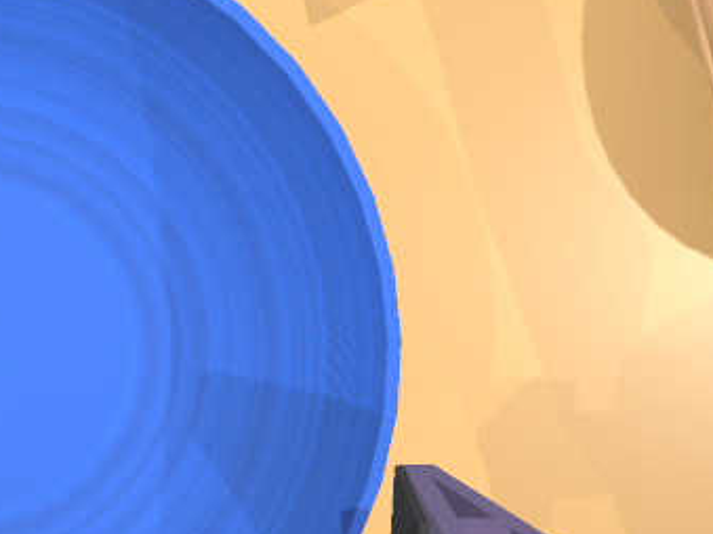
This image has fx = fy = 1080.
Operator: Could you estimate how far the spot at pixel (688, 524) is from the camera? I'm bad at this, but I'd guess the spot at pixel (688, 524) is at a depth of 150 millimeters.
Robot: Approx. 302 millimeters
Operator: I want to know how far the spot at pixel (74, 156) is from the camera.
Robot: Approx. 234 millimeters
